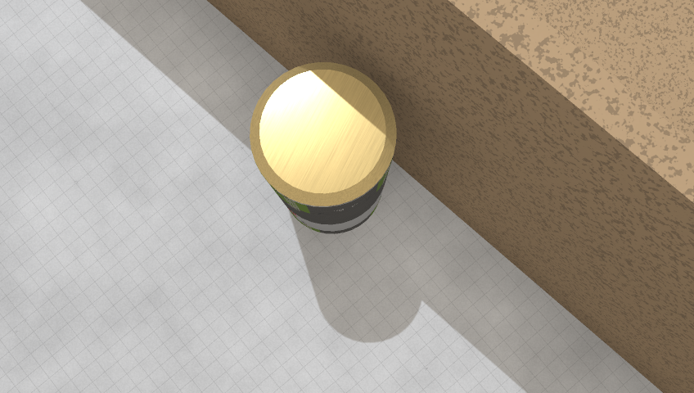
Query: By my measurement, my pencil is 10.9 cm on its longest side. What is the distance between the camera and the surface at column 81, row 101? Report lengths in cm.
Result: Approx. 39.8 cm.
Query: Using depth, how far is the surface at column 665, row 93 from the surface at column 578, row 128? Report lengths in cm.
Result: Approx. 24.5 cm.
